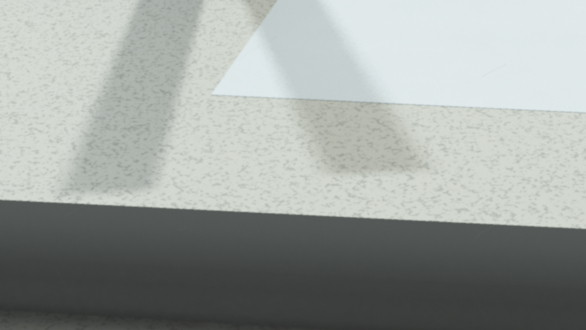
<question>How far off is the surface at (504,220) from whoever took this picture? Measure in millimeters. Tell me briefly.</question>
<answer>394 mm or so.</answer>
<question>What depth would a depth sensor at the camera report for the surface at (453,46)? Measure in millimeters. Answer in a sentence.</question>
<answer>I'd say 514 mm.</answer>
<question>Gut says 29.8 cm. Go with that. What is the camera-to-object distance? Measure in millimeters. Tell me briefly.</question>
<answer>Roughly 514 mm.</answer>
